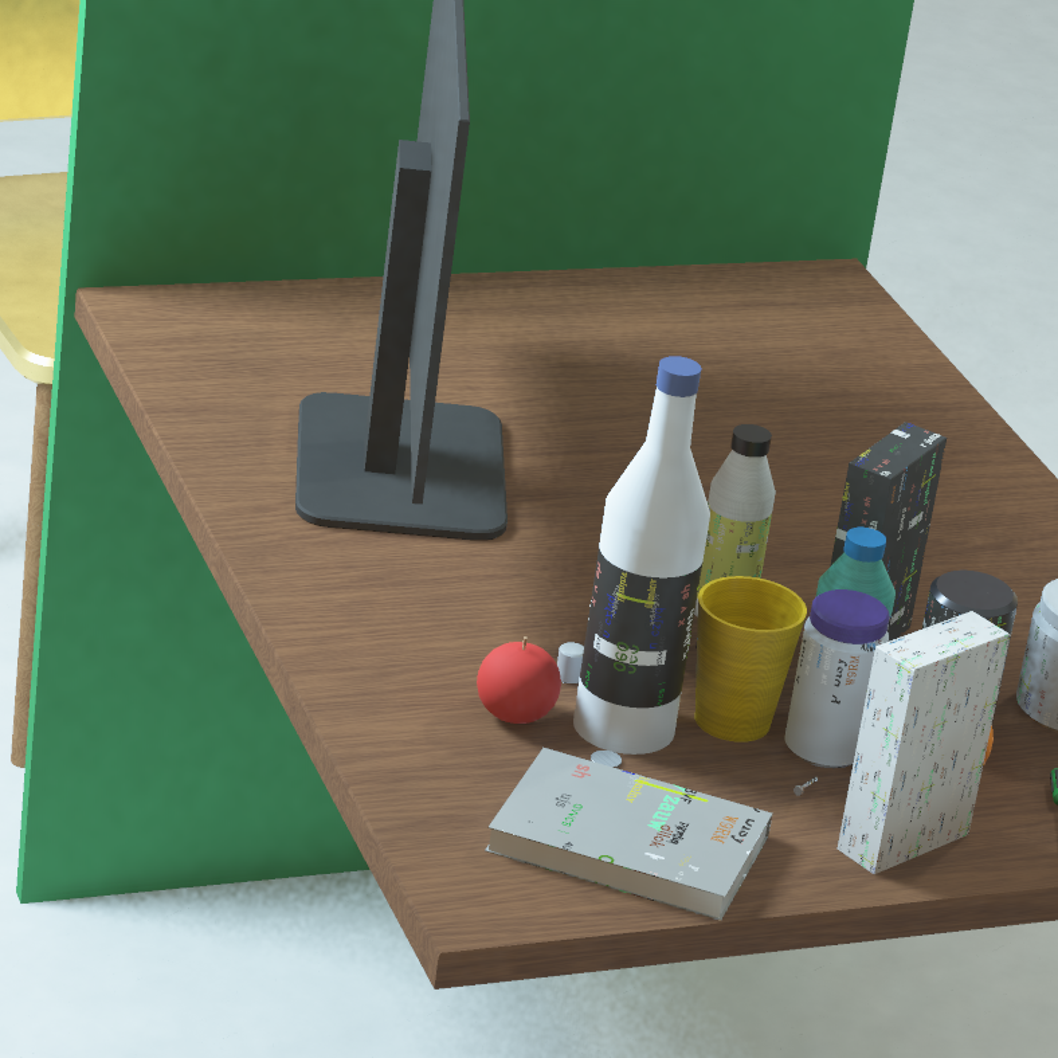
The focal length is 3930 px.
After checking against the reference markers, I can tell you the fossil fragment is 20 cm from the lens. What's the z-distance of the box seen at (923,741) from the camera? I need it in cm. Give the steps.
Real span ≈ 18.2 cm
Opposite edges: (898, 864), (946, 621)
Apparent span = √((946 − 898)² + (864 − 621)²) = 248 px
Distance = focal length × real span ÷ apparent span = 3930 × 18.2 ÷ 248 = 288.4 cm
